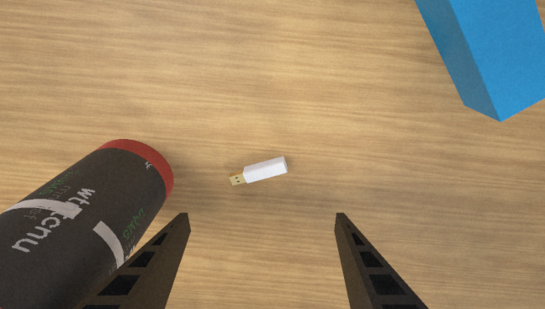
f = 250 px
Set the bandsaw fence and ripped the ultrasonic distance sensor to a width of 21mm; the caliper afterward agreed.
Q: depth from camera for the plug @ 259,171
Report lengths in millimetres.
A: 187
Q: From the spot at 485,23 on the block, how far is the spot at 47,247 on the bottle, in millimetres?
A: 225
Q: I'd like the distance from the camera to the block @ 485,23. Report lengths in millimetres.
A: 115
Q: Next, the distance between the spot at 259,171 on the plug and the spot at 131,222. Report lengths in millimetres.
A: 85
